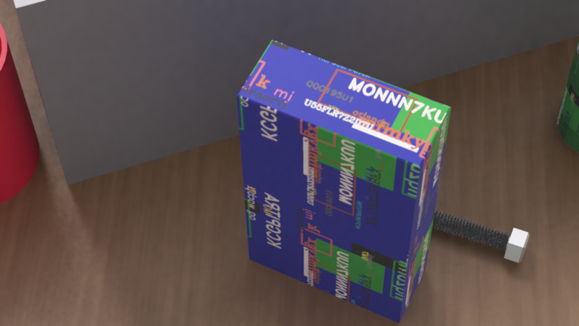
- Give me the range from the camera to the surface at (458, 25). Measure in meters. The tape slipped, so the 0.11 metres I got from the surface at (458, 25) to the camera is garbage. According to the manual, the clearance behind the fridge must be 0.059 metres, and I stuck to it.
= 0.807
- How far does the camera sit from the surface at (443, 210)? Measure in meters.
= 0.791
